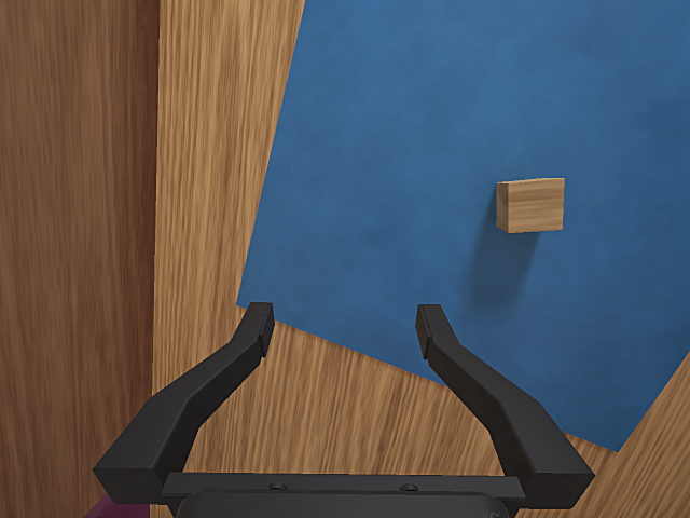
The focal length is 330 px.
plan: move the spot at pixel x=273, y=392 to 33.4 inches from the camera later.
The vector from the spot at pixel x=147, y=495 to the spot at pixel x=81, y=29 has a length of 20.8 inches.
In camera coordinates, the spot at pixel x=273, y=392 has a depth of 13.9 inches.
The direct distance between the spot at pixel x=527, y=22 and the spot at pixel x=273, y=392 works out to 15.2 inches.
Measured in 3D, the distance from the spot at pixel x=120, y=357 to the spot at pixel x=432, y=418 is 21.4 inches.
